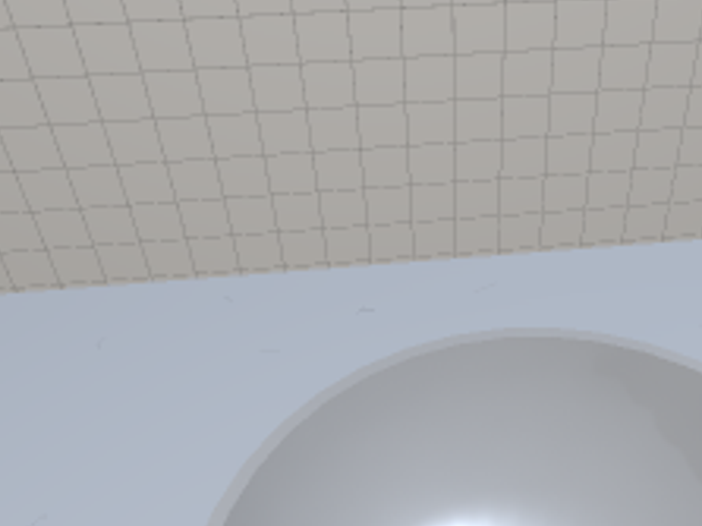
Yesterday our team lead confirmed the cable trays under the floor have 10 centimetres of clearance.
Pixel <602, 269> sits 26 centimetres from the camera.
